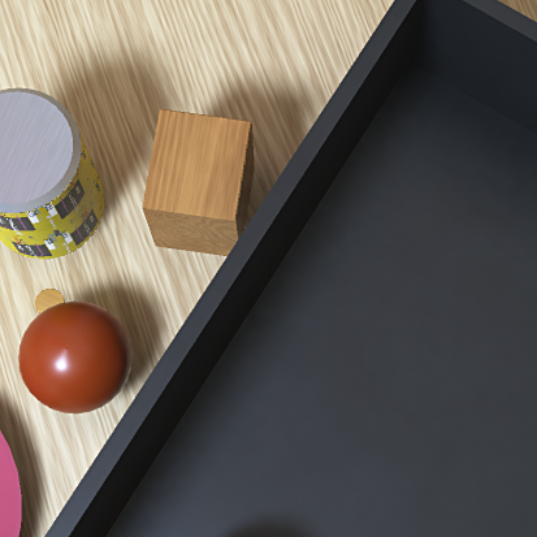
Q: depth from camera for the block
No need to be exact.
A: Close to 78 cm.
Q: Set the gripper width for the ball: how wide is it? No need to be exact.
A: Approximately 6 cm.
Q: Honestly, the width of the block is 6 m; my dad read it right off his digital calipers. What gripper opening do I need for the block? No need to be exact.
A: It looks closer to 6 cm, so I'd double-check that 6 m.
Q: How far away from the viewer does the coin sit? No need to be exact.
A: The coin sits about 84 cm away.
